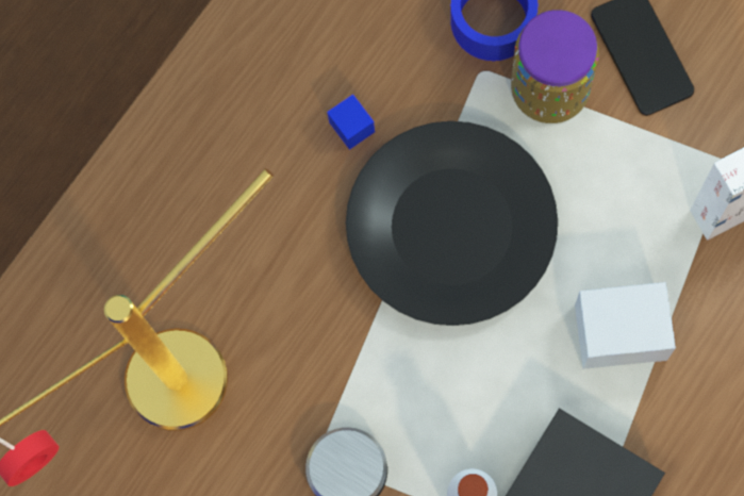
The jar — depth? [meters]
I'd estimate 1.82 metres.
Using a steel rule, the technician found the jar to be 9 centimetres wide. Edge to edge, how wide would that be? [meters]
0.09 metres
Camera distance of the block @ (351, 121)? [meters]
It's 2 metres away.
